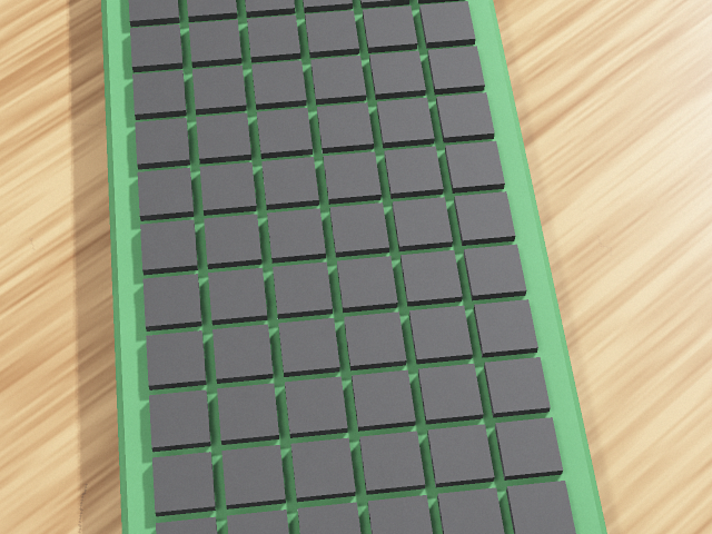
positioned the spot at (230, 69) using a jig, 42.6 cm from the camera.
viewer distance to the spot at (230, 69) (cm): 42.6
